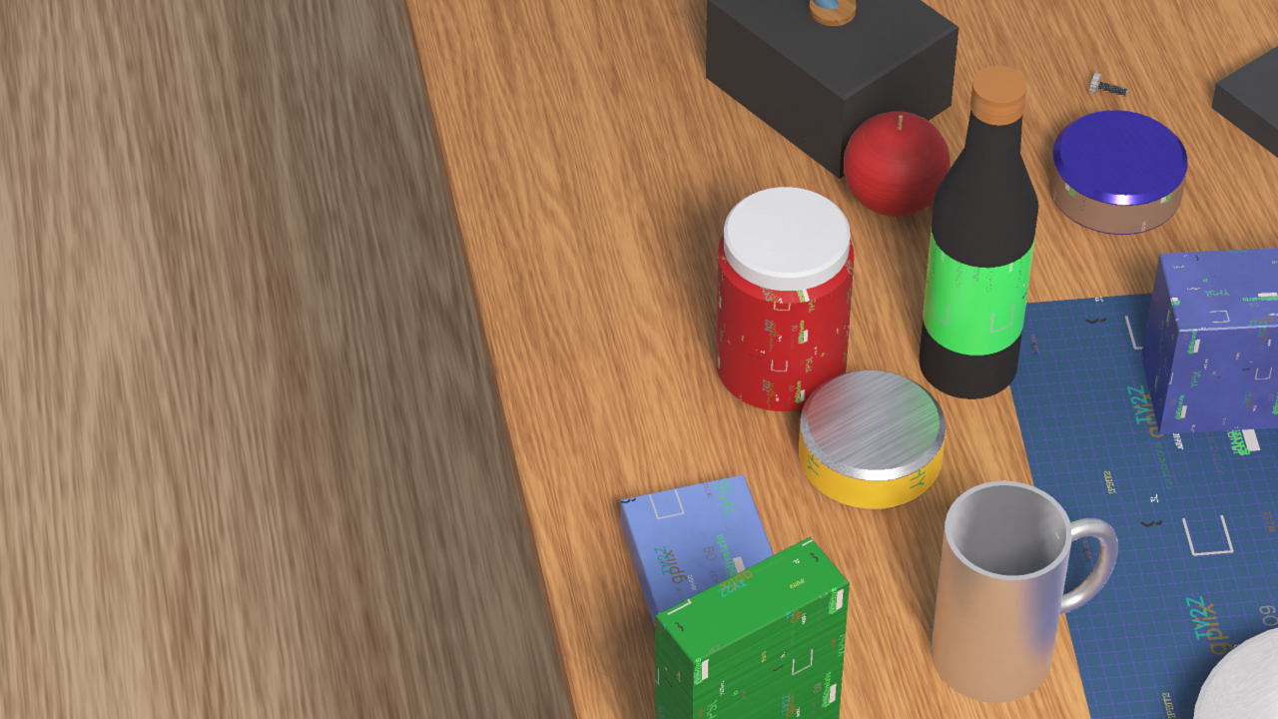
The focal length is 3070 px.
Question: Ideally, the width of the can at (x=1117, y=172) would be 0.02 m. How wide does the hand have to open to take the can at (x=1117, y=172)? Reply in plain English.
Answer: Somewhere near 0.08 m.

